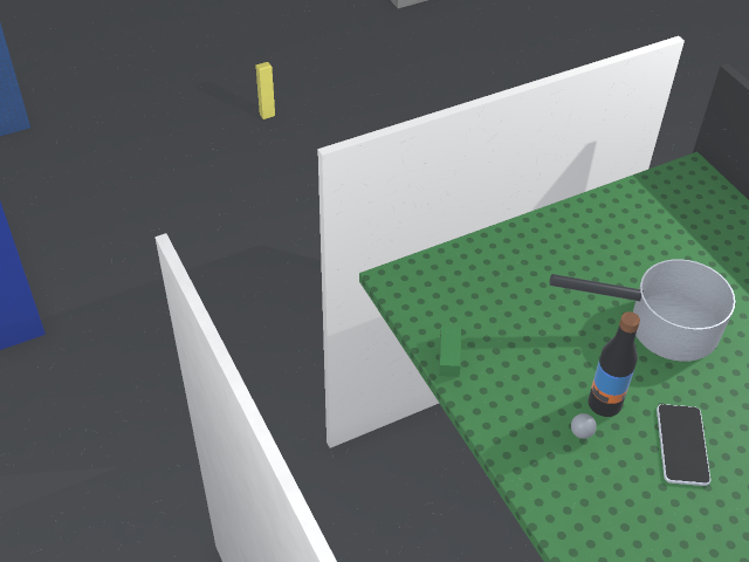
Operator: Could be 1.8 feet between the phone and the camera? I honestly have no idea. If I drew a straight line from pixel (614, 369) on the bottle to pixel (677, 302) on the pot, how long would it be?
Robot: 1.1 feet.
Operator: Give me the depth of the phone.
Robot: 5.9 feet.
